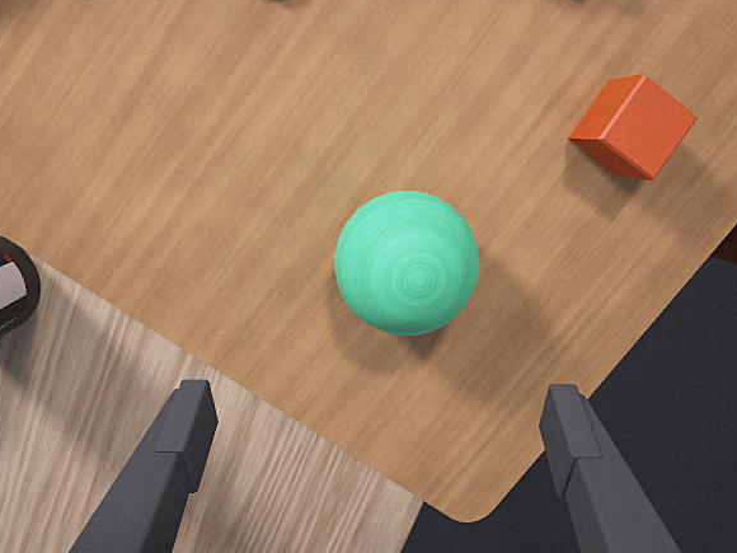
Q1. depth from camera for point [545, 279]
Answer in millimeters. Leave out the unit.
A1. 311

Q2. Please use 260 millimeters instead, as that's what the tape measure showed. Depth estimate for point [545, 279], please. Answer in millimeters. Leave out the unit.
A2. 260

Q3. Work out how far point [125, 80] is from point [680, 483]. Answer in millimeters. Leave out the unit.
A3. 1331

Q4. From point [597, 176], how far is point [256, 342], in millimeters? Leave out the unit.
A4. 167

